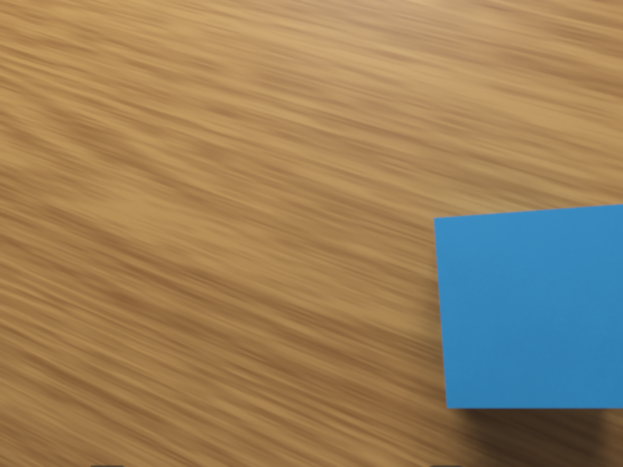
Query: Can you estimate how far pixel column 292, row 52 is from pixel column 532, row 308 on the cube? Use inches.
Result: 5.2 inches.
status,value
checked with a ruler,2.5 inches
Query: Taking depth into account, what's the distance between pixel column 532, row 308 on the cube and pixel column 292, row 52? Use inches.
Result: 2.5 inches.
